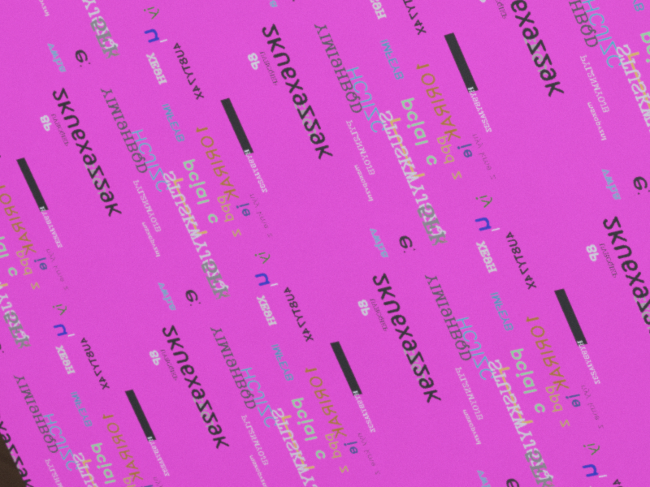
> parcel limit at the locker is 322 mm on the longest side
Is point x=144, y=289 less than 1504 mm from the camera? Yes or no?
yes
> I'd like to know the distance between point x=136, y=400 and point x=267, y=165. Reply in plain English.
That's roughly 86 mm.
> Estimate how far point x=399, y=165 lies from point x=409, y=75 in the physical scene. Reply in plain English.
Roughly 24 mm.
